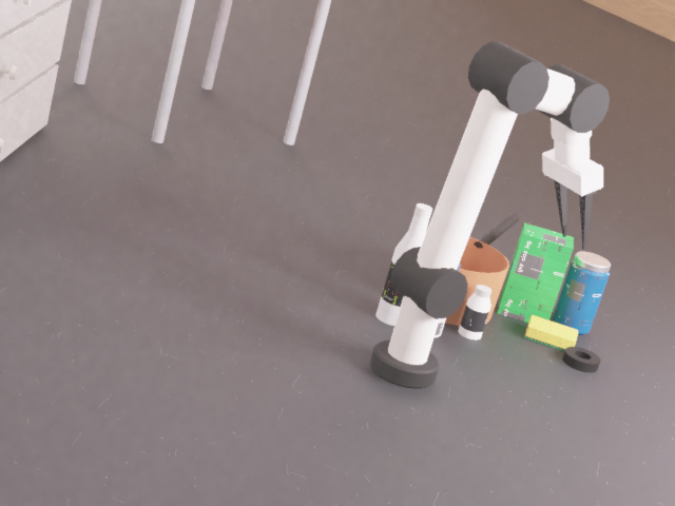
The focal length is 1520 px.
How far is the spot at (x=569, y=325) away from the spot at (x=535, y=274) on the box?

13 cm.

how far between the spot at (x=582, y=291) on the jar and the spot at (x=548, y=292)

7 cm.

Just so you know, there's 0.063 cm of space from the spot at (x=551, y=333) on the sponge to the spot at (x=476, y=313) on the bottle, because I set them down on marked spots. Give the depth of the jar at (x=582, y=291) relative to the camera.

299 cm.

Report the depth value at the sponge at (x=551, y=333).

292 cm.

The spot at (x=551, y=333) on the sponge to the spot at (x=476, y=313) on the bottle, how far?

Roughly 17 cm. The 0.063 cm figure must have the wrong number or unit.

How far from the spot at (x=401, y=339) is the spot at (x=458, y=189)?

28 cm.

